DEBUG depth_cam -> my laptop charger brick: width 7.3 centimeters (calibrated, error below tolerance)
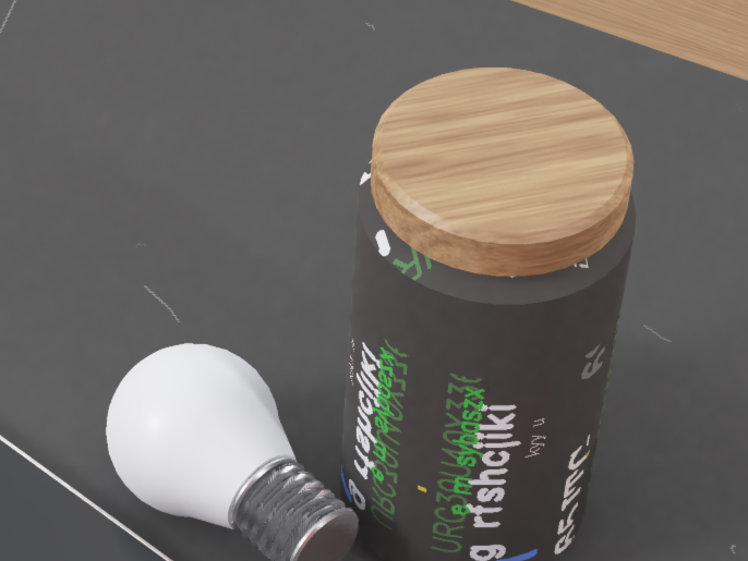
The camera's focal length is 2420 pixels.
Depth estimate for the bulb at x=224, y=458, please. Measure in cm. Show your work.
Real span ≈ 4.0 cm
Edges: (205, 521), (272, 396)
Span in the image = √((272 - 205)² + (521 - 396)²) = 142 px
Distance from the camera = focal length · real span / span in the image = 2420 · 4.0 / 142 = 68.2 cm
